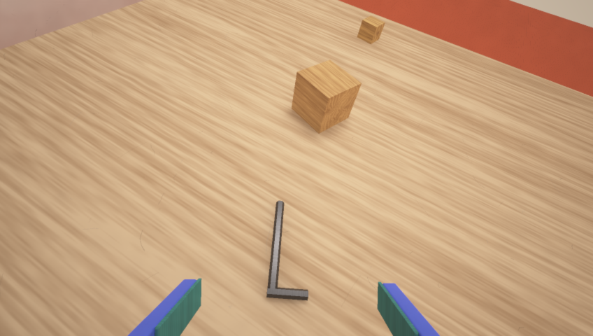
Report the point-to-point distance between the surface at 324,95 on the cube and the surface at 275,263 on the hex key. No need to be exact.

The distance is about 16cm.

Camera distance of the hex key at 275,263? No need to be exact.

That's 20cm.

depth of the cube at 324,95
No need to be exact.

The camera is 26cm from the cube at 324,95.

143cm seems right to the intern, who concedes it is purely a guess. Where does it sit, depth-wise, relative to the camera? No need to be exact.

Roughly 26cm from the viewpoint.

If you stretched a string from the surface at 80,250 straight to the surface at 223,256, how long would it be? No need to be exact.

About 10cm apart.

